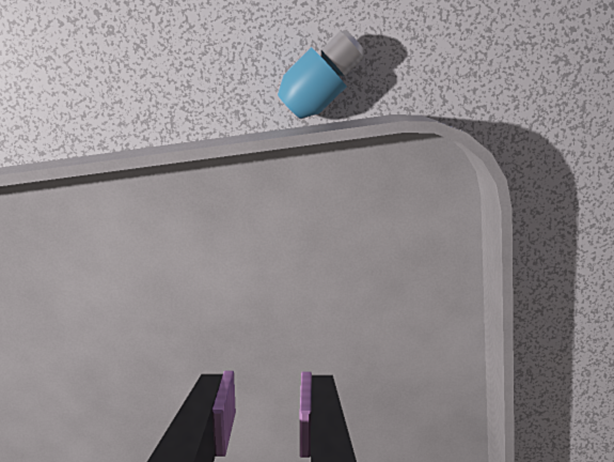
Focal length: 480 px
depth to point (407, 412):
10 inches
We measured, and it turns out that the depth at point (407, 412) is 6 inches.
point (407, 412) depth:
6 inches
